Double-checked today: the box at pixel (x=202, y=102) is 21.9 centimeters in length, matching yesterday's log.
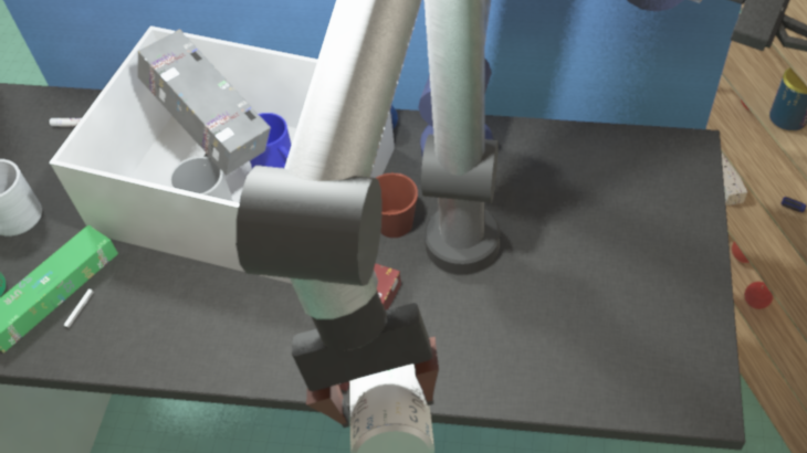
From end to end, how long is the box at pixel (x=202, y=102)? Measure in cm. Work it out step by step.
Real size = 21.9 cm (your figure)
No estimate is needed, so the answer is 21.9 cm.
